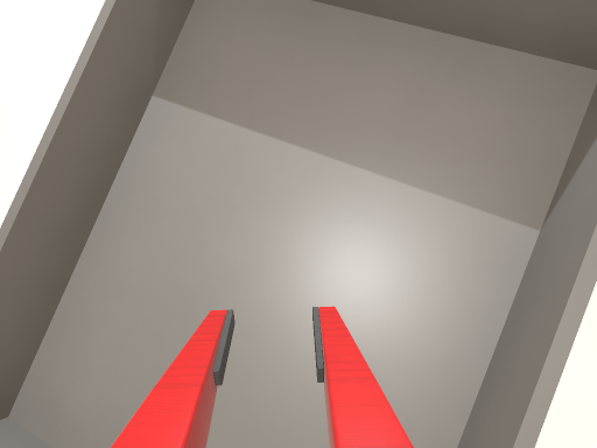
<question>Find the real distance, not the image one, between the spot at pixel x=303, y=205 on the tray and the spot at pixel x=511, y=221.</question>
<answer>My estimate is 9.5 cm.</answer>
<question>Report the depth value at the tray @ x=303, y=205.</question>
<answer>The depth is 18.7 cm.</answer>
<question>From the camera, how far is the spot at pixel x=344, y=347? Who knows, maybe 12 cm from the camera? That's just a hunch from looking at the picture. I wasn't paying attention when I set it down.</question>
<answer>About 11.2 cm from the camera.</answer>
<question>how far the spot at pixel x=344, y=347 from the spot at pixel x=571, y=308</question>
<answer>approx 7.3 cm</answer>
